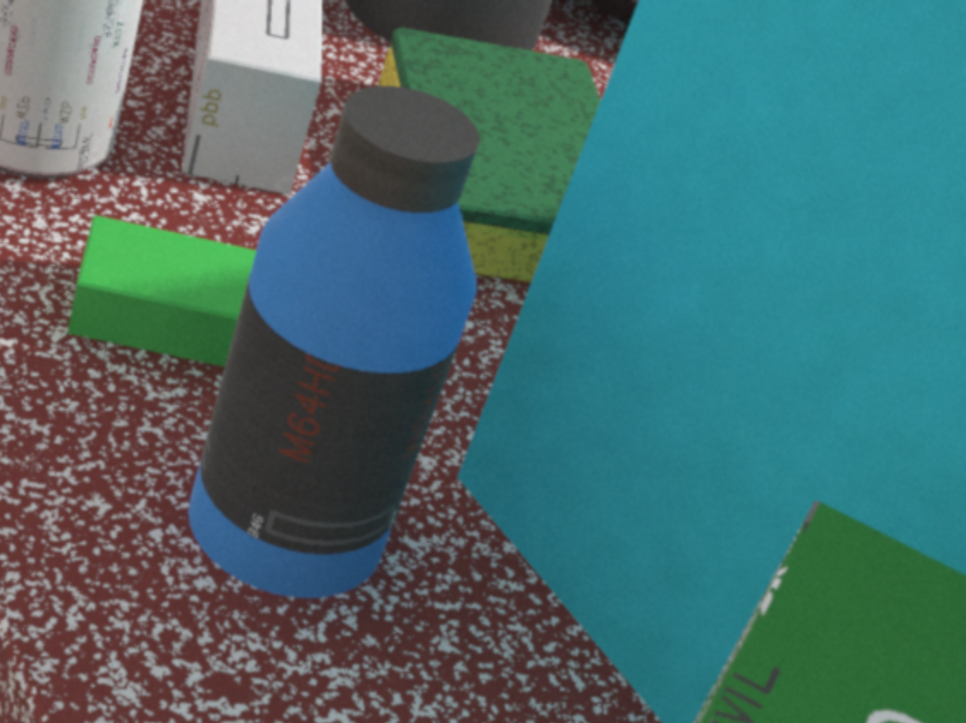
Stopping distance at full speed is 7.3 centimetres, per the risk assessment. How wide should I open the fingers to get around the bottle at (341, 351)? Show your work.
Depth: about 42.9 cm
Opposite edges: (242, 307), (445, 375)
Apparent span = sqrt((445 - 242)^2 + (375 - 307)^2) = 214 px
Focal length: about 1890 px
Actual span = depth * apparent span / focal length = 42.9 * 214 / 1890 = 4.9 cm
